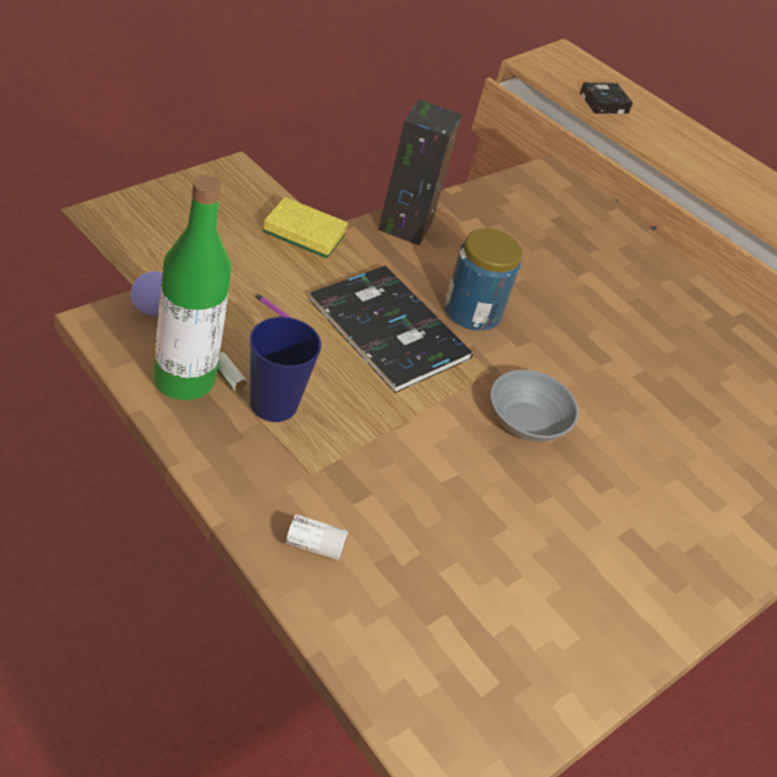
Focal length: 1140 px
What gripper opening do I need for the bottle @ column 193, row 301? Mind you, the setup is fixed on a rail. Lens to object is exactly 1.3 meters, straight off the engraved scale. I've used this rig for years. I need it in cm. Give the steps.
Depth = 130.0 cm, as given
Edge pixels: (161, 283), (228, 291)
Size in the image = √((228 − 161)² + (291 − 283)²) = 67 px
Physical size = depth × size in the image ÷ focal length = 130.0 × 67 ÷ 1140 = 7.6 cm
